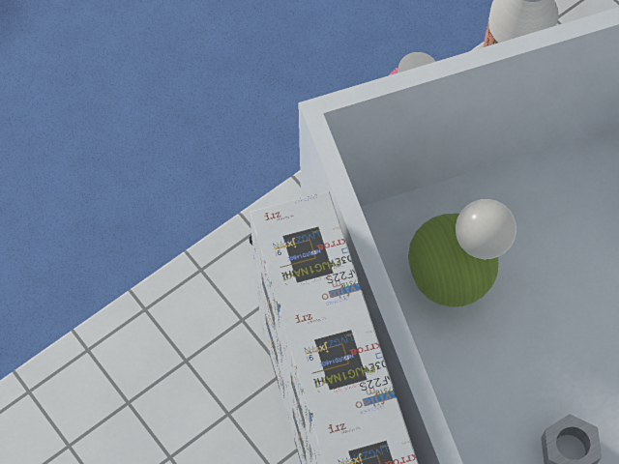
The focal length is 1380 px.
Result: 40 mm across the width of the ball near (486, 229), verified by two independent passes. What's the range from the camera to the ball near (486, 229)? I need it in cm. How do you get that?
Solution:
Actual span = 4.0 cm (as stated)
Endpoints: (456, 229), (515, 229)
Span in pixels = 515 − 456 = 59 px
Depth = focal length × actual span ÷ span in pixels = 1380 × 4.0 ÷ 59 = 93.6 cm
